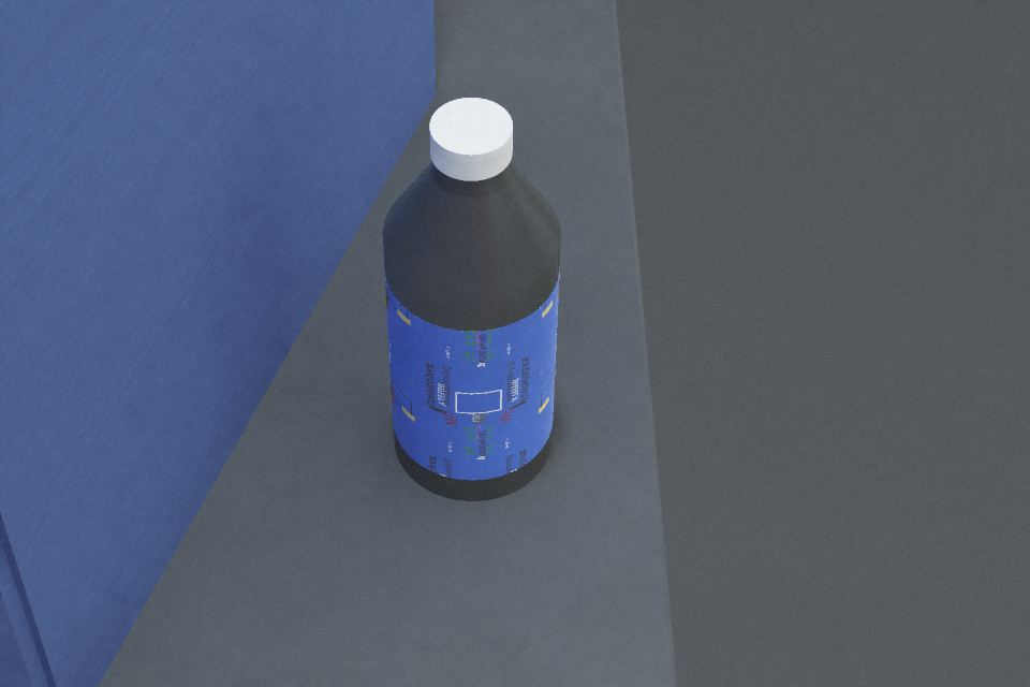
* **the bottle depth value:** 73 cm
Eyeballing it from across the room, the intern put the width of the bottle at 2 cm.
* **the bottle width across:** 7 cm
